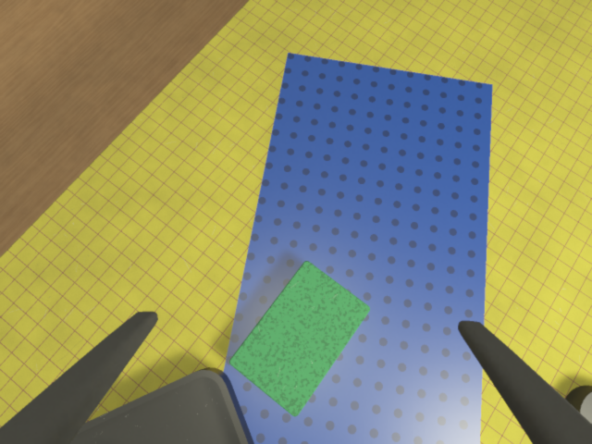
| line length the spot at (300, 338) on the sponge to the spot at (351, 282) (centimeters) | 7.3 |
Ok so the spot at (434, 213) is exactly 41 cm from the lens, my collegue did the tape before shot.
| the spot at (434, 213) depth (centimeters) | 41 |
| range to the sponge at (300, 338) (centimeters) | 34.8 |
